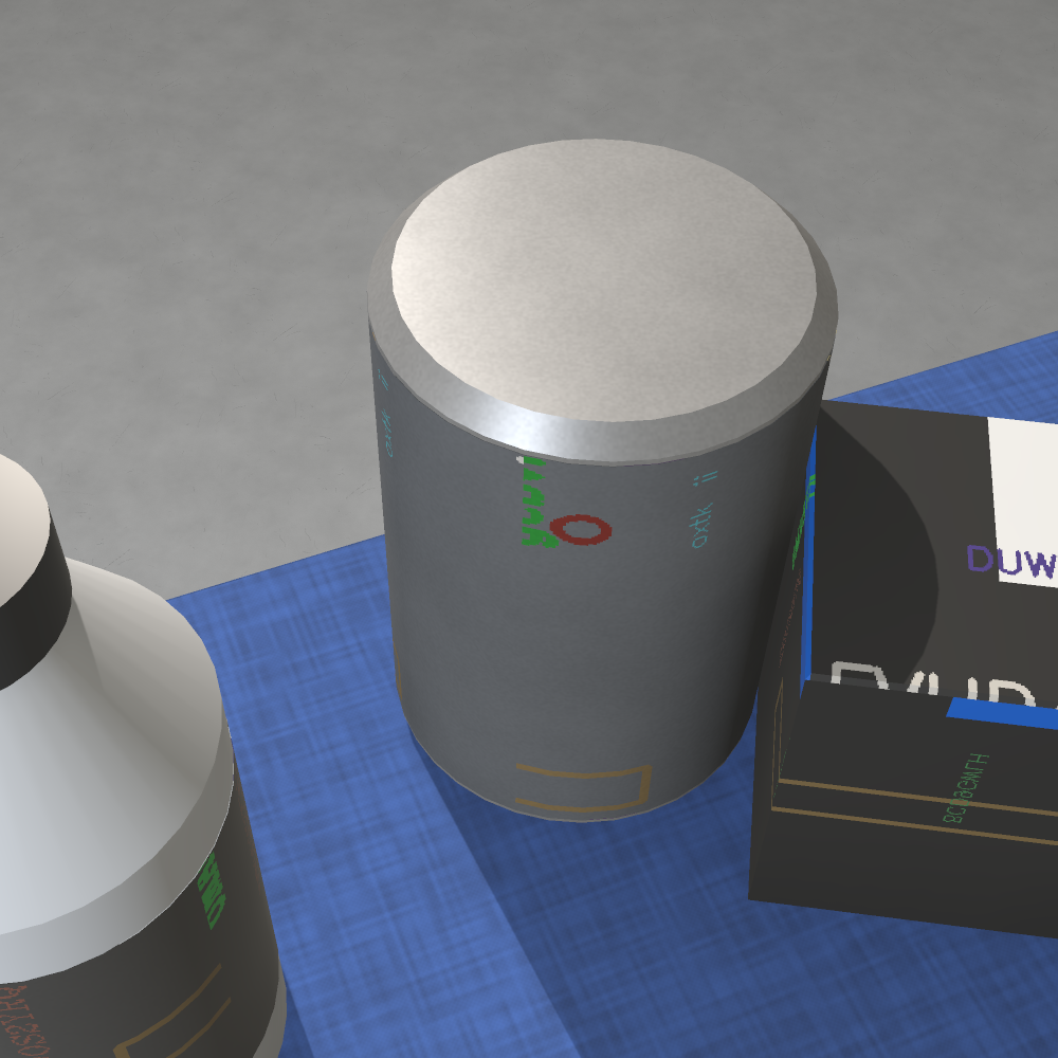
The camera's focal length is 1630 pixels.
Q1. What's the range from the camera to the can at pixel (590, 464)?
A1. About 9.2 inches

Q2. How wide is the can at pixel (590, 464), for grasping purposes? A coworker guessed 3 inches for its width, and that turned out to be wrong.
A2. About 2.8 inches

